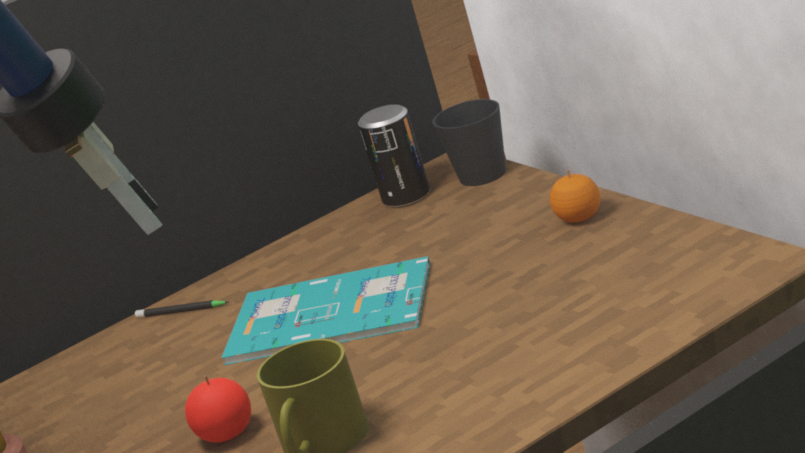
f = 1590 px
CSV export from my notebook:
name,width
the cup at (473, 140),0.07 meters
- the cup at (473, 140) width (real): 0.07 meters
